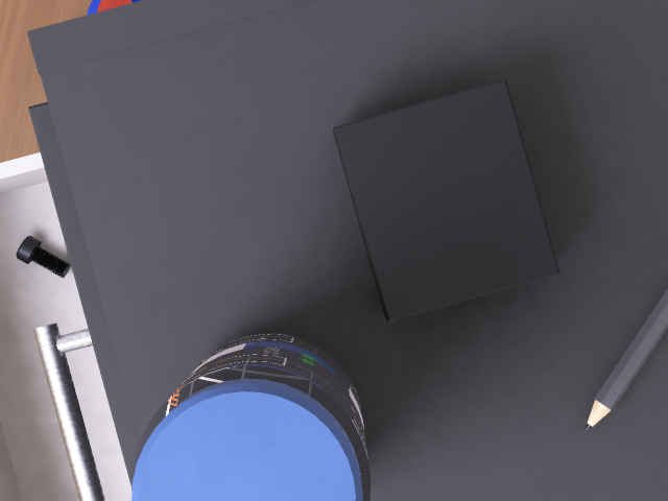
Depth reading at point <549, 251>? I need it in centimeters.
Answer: ~45 centimetres
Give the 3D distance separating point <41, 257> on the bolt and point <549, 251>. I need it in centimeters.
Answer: ~38 centimetres
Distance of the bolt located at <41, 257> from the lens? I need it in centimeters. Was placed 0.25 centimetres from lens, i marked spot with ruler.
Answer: About 74 centimetres, going by the photo. Is 0.25 centimetres a typo?
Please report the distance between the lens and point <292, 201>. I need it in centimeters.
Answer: ~48 centimetres
